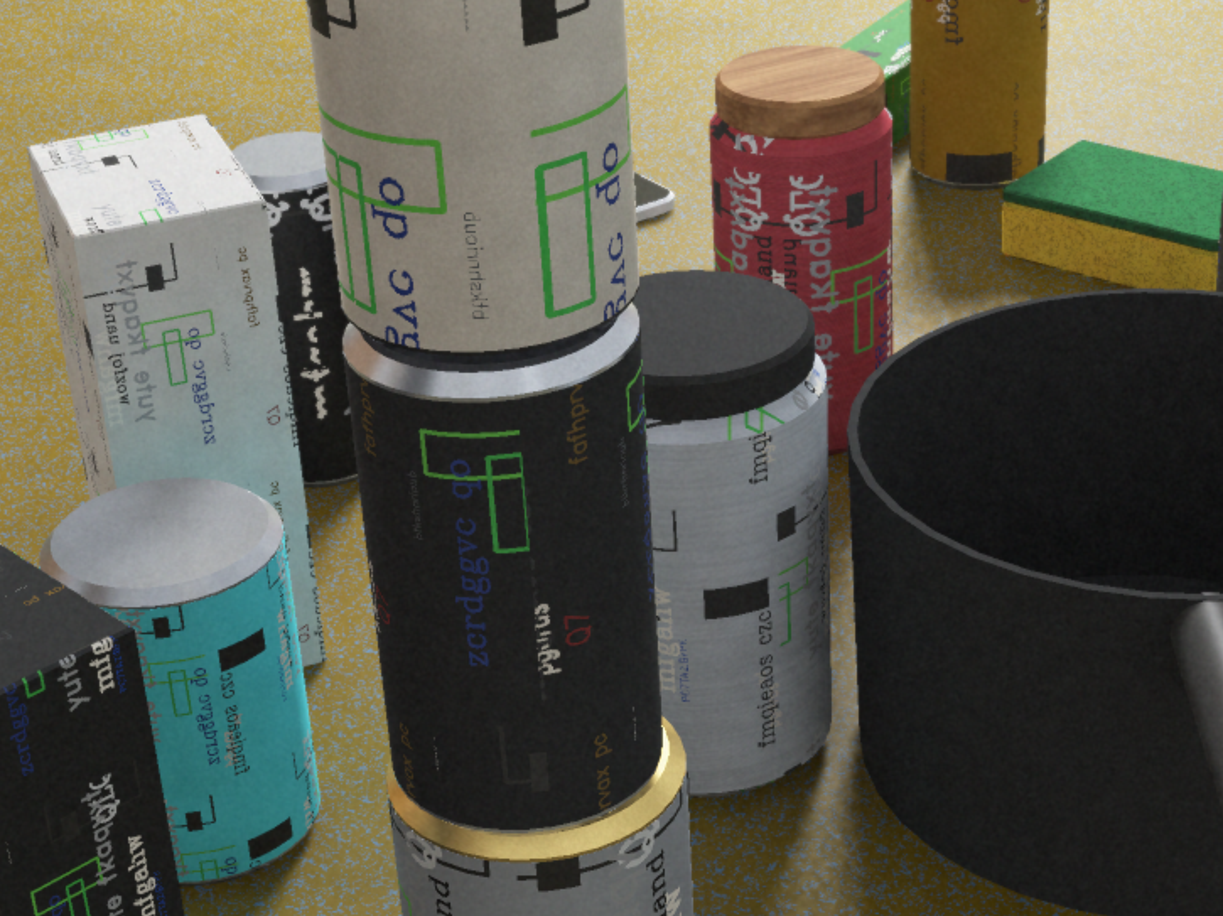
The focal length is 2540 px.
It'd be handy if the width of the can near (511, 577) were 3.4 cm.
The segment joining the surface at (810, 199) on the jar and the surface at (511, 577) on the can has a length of 42.9 cm.
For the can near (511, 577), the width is 6.4 cm.
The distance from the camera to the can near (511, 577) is 55.7 cm.
